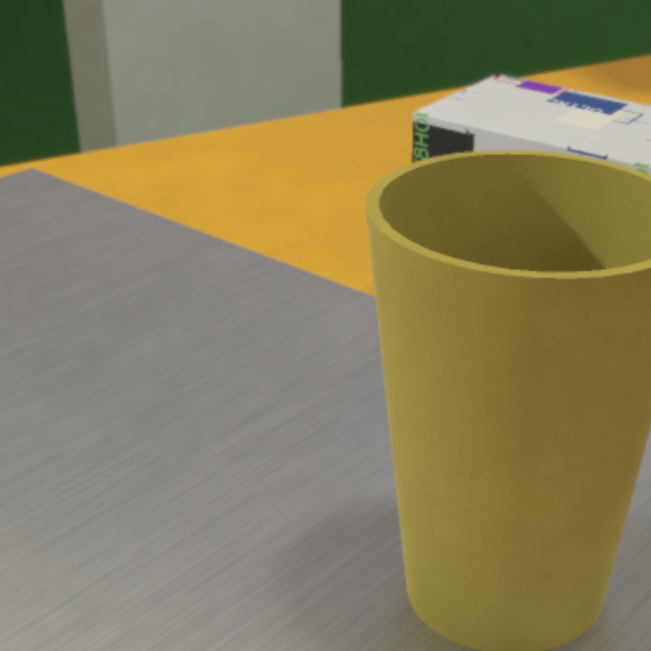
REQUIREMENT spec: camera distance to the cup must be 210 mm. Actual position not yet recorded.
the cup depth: 264 mm
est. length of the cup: 123 mm
